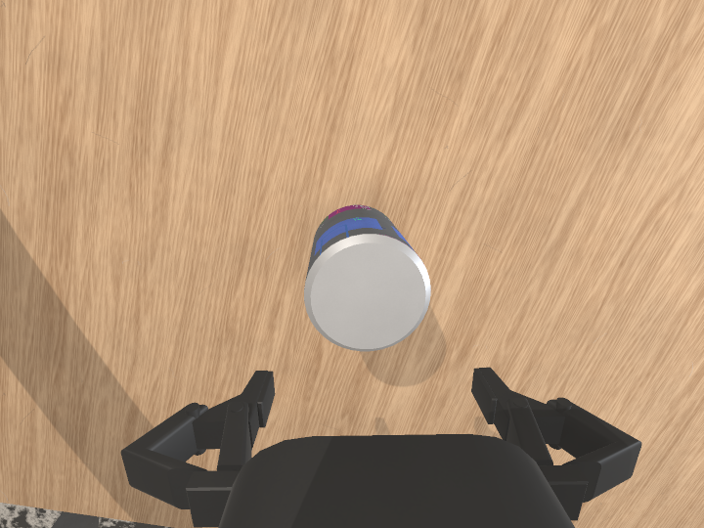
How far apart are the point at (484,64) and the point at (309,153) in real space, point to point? 14.8 cm
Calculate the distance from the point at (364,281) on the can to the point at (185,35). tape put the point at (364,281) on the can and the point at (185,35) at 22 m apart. 22 m can't be right. It looks like about 21.8 cm.
